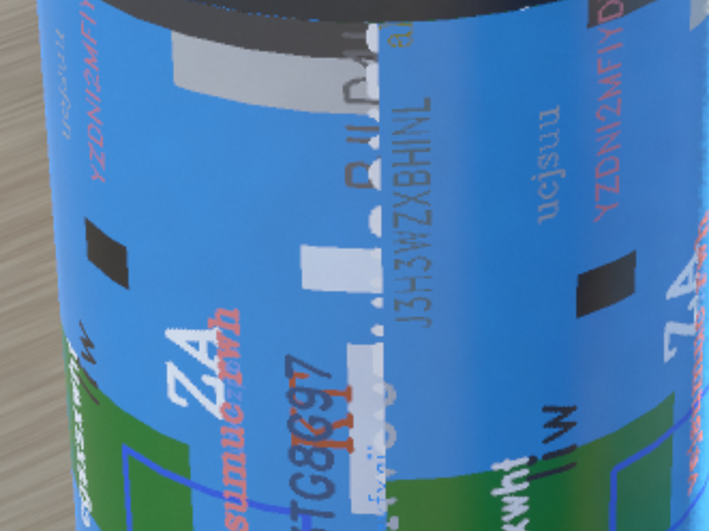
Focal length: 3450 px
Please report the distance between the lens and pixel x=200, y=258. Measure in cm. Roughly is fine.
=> approximately 41 centimetres
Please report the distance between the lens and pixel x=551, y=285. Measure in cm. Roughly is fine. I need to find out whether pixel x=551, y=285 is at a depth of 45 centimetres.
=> approximately 41 centimetres
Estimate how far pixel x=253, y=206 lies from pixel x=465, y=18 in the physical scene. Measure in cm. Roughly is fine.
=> approximately 4 centimetres
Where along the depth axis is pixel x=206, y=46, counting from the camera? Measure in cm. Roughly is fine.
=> approximately 40 centimetres
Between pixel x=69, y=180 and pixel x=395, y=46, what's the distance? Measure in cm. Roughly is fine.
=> approximately 6 centimetres
